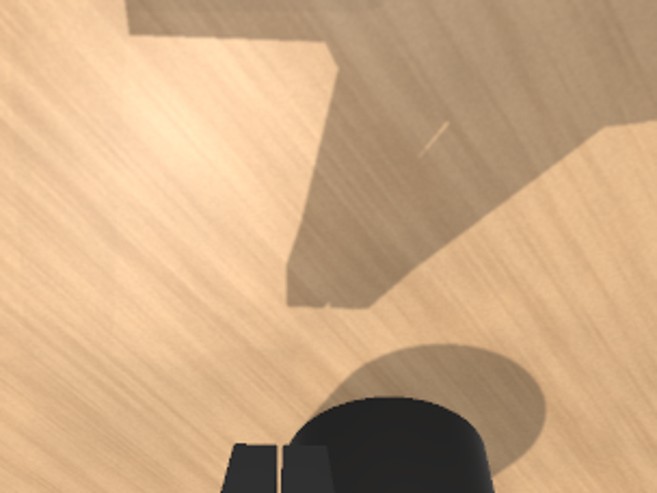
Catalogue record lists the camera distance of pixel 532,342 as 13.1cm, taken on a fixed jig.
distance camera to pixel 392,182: 11cm
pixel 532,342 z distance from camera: 13.1cm
